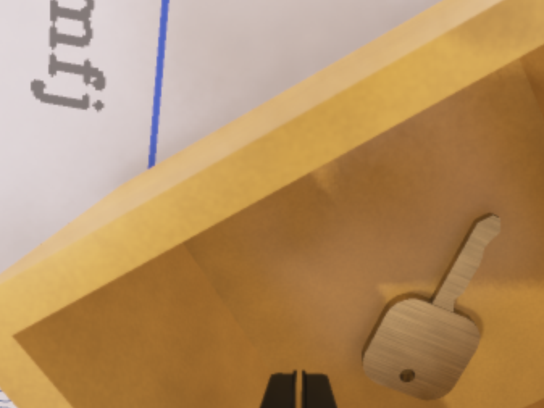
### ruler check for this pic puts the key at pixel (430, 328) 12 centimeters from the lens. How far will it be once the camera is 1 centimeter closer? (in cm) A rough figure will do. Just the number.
11

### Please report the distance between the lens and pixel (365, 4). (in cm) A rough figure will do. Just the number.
11

